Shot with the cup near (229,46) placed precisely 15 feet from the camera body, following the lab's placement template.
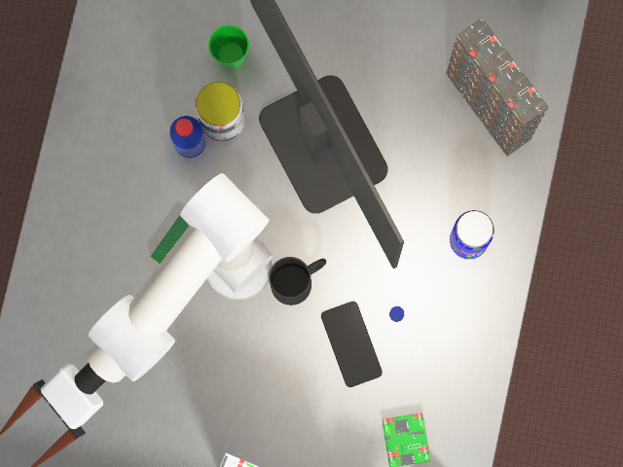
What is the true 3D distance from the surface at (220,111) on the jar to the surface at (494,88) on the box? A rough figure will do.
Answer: It comes to 2 feet.
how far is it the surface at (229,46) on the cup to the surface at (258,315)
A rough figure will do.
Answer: I get 2 feet.
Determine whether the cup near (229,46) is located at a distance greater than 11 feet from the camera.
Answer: Yes.
